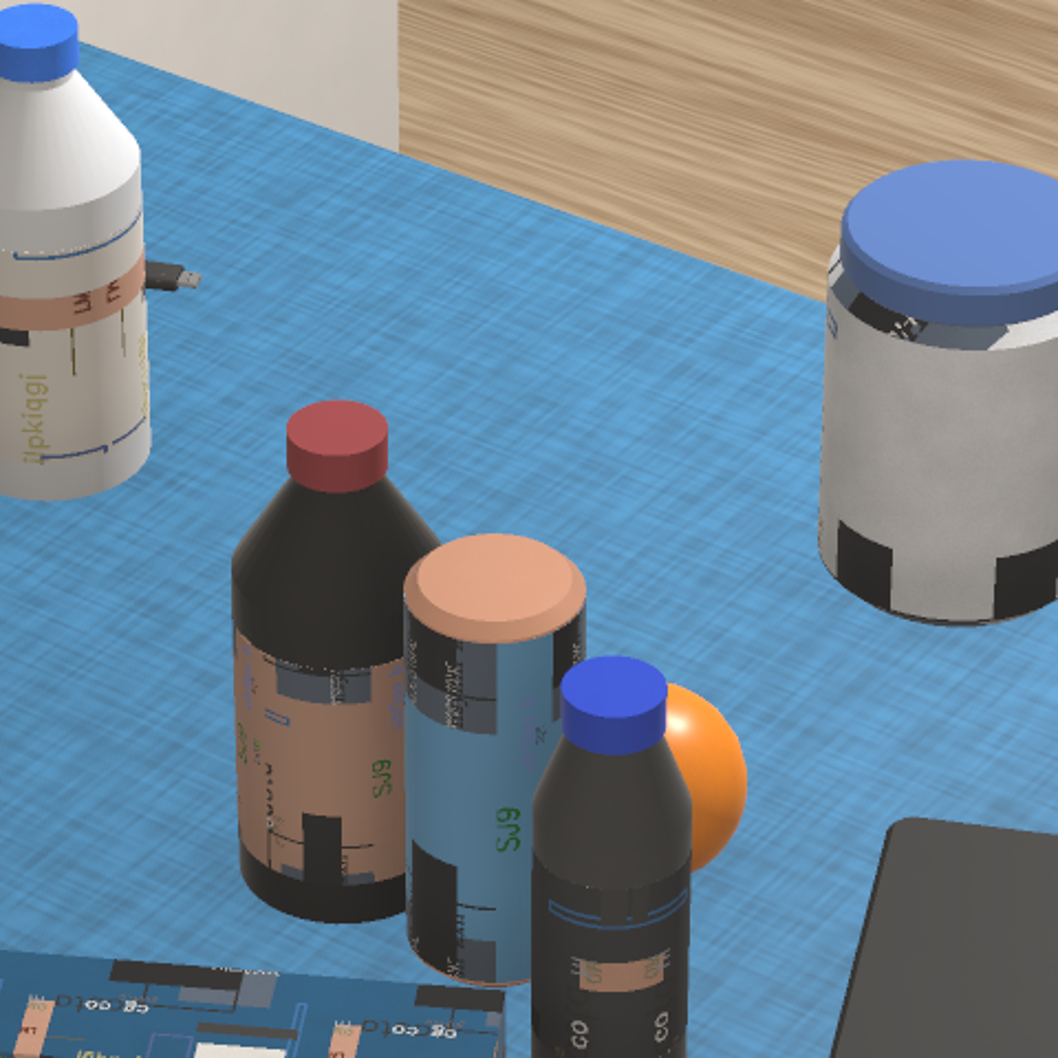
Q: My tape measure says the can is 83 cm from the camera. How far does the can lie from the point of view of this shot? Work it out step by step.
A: Depth ≈ 83.0 cm (from the question)
Answer: 83.0 cm
